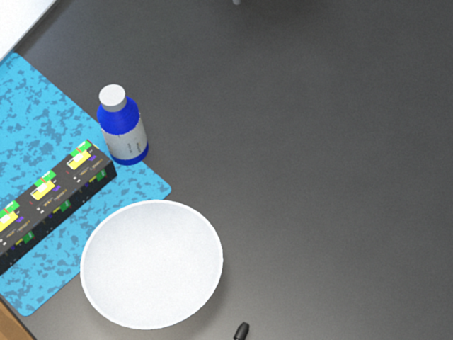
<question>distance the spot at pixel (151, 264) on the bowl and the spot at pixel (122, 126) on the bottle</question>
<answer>About 0.17 m, straight-line.</answer>
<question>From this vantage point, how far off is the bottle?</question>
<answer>Its depth is about 1.25 m.</answer>
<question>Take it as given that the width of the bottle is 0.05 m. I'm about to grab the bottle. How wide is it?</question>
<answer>0.05 m</answer>
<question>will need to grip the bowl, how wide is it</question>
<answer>0.17 m wide.</answer>
